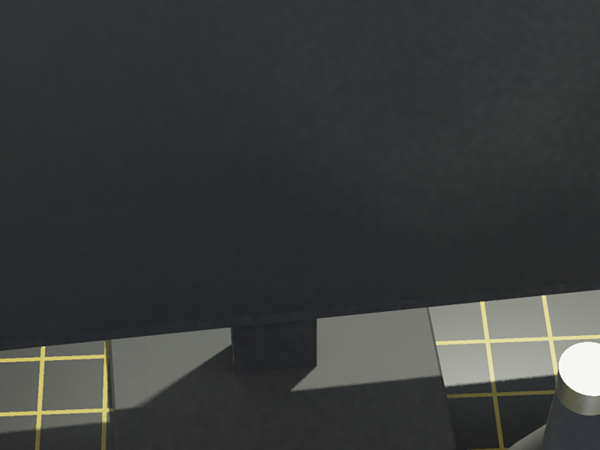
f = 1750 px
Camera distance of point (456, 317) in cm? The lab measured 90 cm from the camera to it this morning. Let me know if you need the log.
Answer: 90 cm
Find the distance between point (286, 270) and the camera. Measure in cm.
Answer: 79.6 cm
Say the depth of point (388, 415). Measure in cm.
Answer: 85.5 cm
